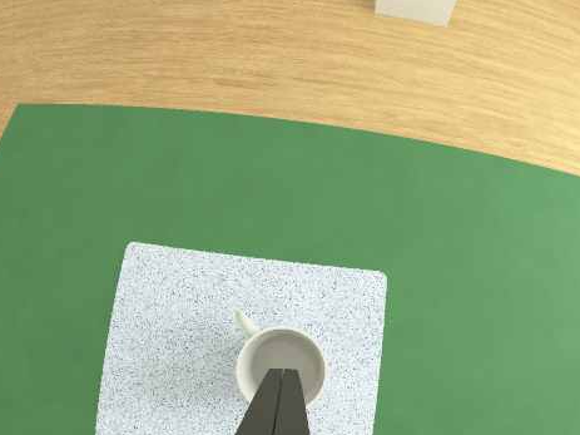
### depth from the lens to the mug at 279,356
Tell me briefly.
434mm from the camera.

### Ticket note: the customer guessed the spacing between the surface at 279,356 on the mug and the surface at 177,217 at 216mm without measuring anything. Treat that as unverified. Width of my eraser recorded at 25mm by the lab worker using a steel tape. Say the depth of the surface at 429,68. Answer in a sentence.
It's about 1400mm away.

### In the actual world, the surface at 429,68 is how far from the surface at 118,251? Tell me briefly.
Roughly 1385mm.

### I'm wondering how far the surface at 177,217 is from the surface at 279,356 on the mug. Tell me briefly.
roughly 232mm

